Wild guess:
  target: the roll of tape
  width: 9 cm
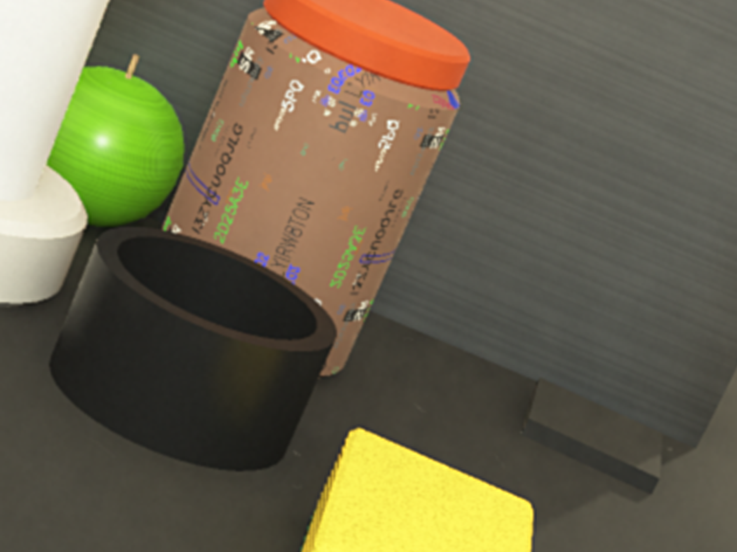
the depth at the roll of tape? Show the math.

True size ~ 8.8 cm
Edges: (72, 302), (308, 397)
Size in pixels = sqrt((308 - 72)**2 + (397 - 302)**2) = 254 px
Focal length ~ 2080 px
Depth = focal length * true size / size in pixels = 2080 * 8.8 / 254 = 72.1 cm
